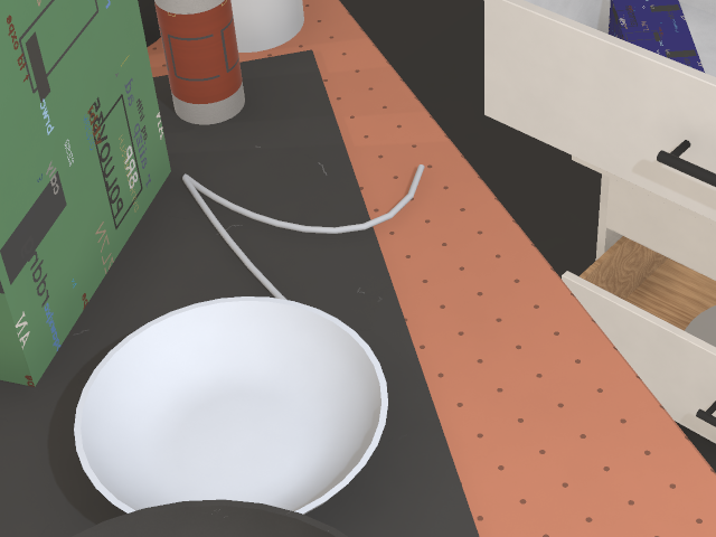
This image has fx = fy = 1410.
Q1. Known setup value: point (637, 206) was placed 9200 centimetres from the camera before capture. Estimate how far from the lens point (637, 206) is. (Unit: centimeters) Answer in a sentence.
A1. It looks closer to 177.7 centimetres, so I'd double-check that 9200 centimetres.

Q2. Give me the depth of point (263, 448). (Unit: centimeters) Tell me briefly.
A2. 64.7 centimetres, roughly.

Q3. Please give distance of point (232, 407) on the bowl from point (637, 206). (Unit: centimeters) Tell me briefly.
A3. Approximately 119.2 centimetres.

